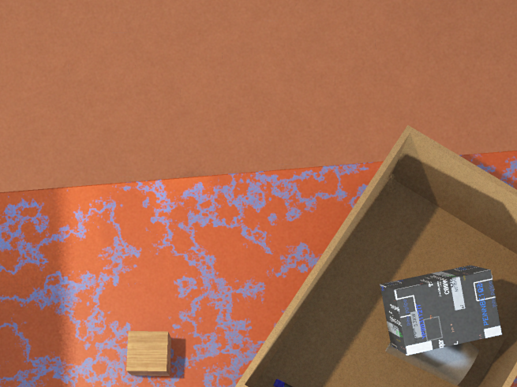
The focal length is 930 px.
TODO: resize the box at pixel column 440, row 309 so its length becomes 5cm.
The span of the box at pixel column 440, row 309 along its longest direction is 13cm.
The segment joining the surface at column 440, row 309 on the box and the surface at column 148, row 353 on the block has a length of 37cm.
